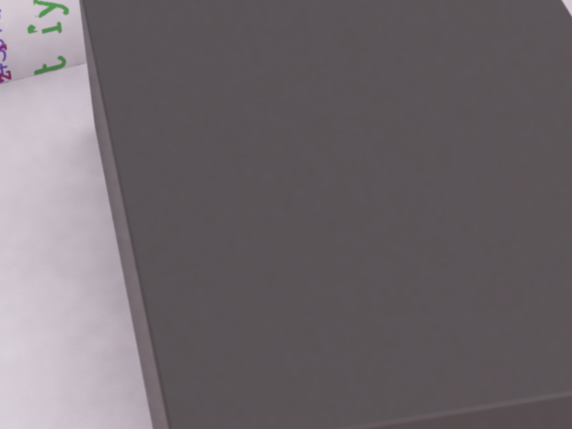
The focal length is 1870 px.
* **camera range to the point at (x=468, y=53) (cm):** 57
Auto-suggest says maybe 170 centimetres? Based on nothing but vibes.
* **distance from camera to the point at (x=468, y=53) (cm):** 57
